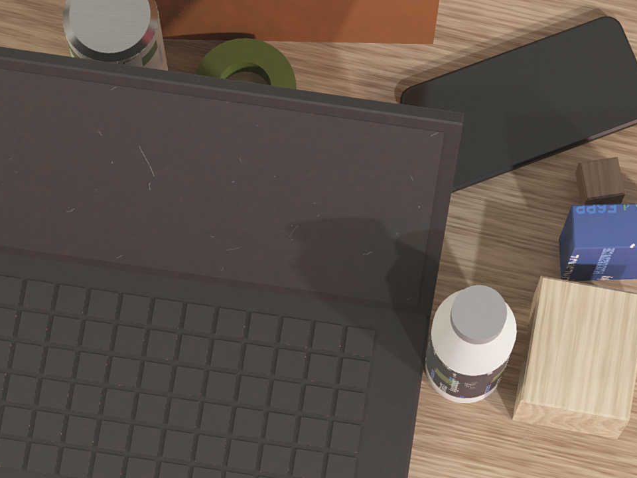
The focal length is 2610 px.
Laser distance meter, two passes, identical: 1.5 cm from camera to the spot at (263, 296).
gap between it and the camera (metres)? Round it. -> 1.5 cm can't be right. It looks like about 1.5 metres.
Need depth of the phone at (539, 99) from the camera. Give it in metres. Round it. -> 1.6 metres, roughly.
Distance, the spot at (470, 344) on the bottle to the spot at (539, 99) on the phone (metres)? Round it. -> I'd say 0.2 metres.
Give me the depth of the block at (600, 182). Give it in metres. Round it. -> About 1.5 metres.
